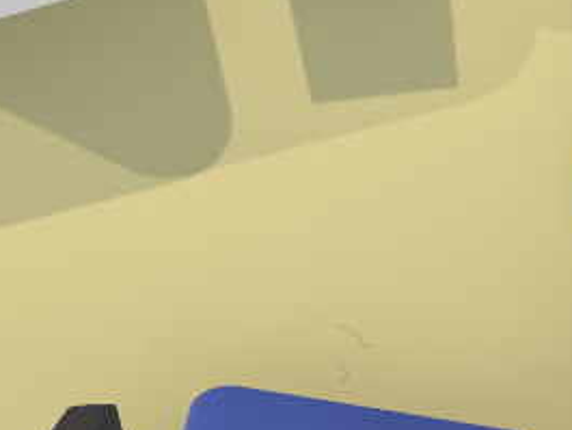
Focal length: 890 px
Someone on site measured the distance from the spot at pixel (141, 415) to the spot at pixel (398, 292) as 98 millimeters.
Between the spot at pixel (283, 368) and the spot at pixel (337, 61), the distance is 106 millimeters.
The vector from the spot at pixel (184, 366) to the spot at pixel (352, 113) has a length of 104 millimeters.
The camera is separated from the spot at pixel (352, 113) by 239 millimeters.
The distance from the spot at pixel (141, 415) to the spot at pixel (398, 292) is 98 millimeters.
